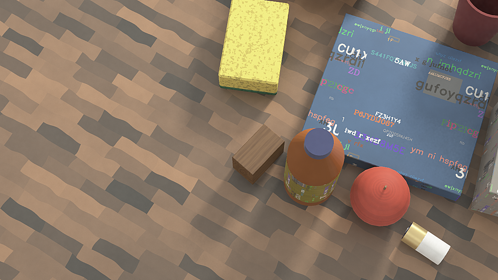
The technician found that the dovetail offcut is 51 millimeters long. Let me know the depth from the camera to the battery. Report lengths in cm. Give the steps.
Physical span ≈ 5.1 cm
Edge pixels: (405, 230), (444, 255)
Span in pixels = √((444 - 405)² + (255 - 230)²) = 46 px
Focal length ≈ 780 px
Depth = focal length × physical span / span in pixels = 780 × 5.1 / 46 = 86.5 cm
